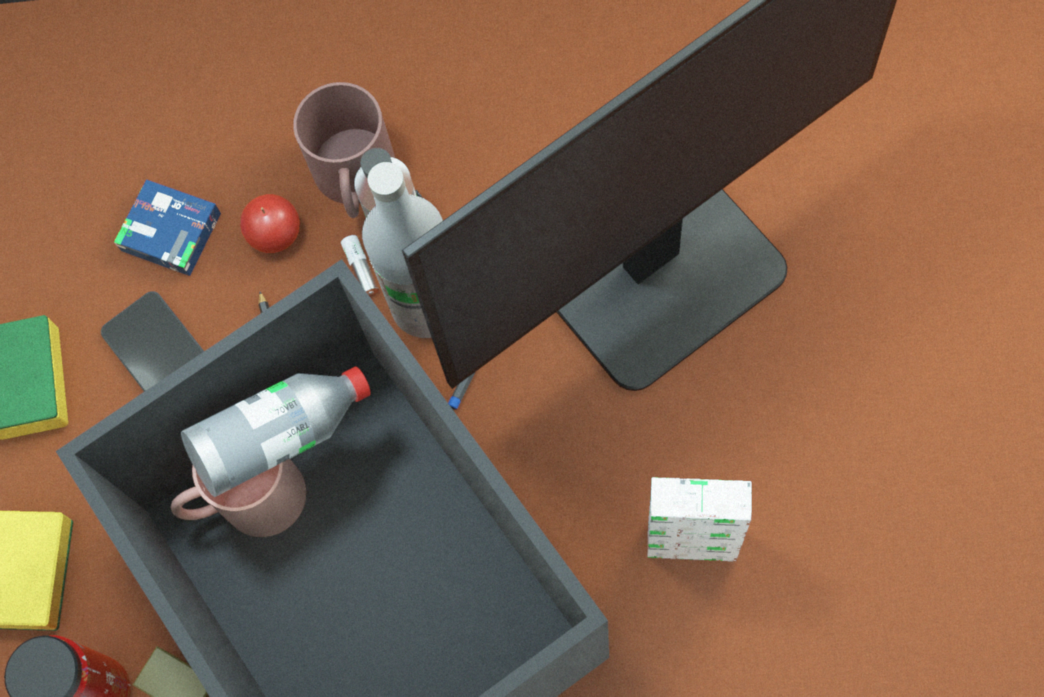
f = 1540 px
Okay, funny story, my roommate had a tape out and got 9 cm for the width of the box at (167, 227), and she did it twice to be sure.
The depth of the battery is 162 cm.
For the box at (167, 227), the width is 9 cm.
